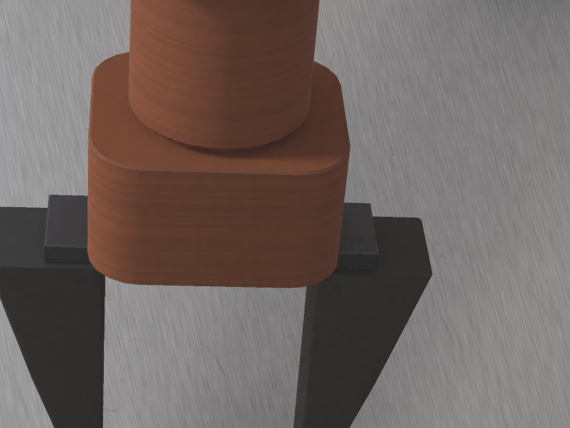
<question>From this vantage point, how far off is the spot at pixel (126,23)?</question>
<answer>87 cm.</answer>
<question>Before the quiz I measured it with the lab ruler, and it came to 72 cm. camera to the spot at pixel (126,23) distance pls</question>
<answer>72 cm.</answer>
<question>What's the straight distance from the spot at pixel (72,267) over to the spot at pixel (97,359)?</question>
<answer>3 cm.</answer>
